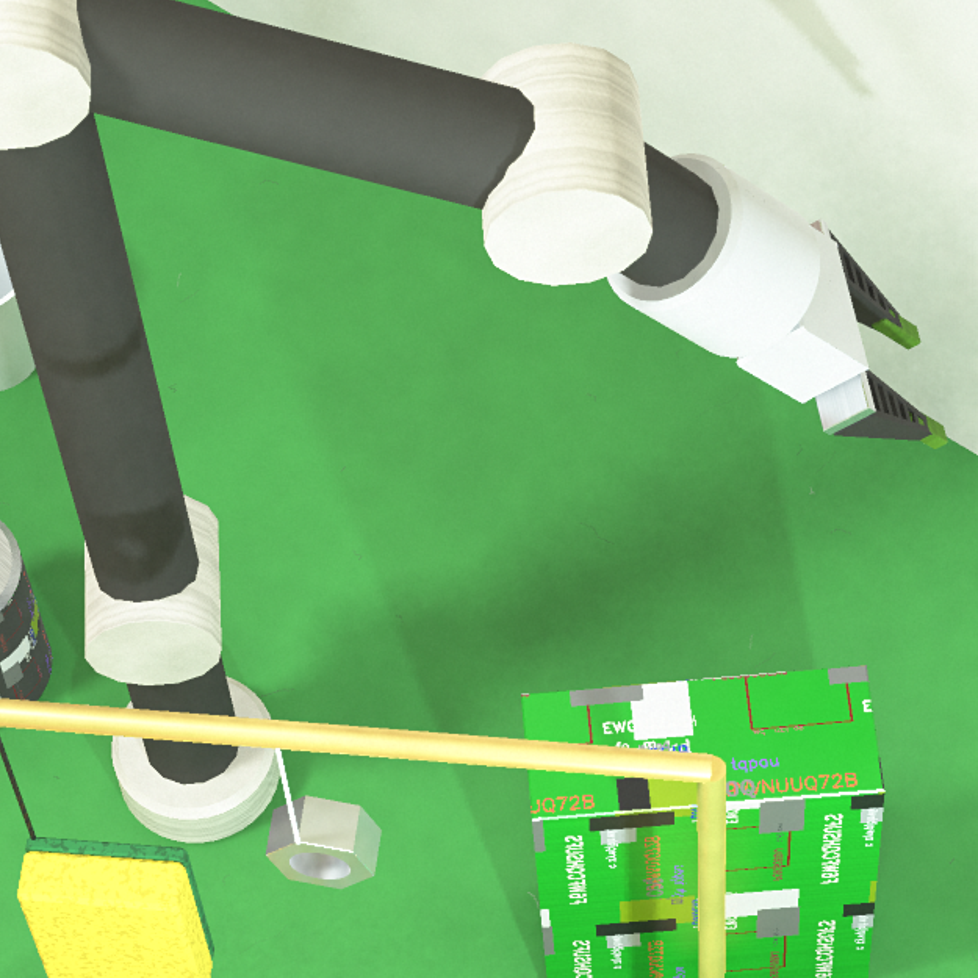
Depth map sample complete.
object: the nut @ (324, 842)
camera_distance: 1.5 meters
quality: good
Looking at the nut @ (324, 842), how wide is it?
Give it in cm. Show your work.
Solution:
Depth = 150.0 cm (as stated)
Opposite edges: (269, 832), (378, 852)
Size in the image = sqrt((378 - 269)^2 + (852 - 832)^2) = 111 px
Focal length: about 3770 px
True size = depth * size in the image / focal length = 150.0 * 111 / 3770 = 4.4 cm
